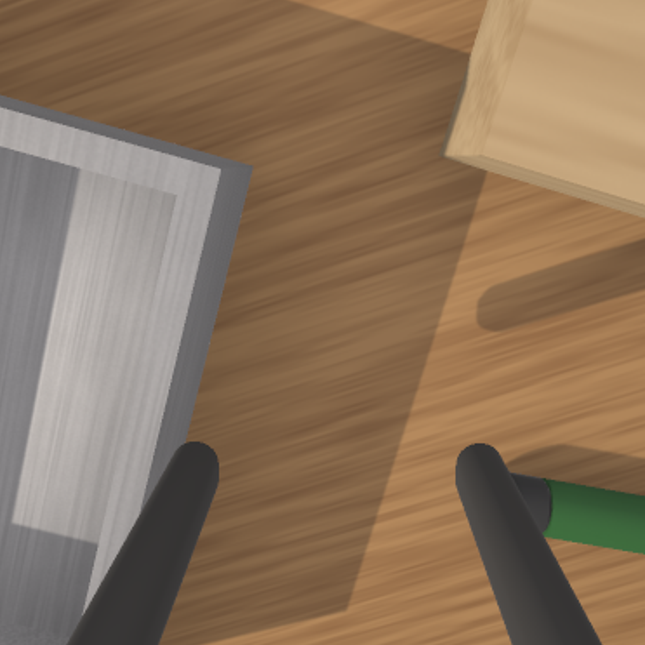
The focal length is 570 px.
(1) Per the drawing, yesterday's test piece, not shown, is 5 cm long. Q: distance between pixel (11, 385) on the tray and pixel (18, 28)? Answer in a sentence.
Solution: They're about 9.2 cm apart.
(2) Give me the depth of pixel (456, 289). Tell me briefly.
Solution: About 15.2 cm from the camera.
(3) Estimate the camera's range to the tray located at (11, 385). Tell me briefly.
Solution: Approximately 16.2 cm.
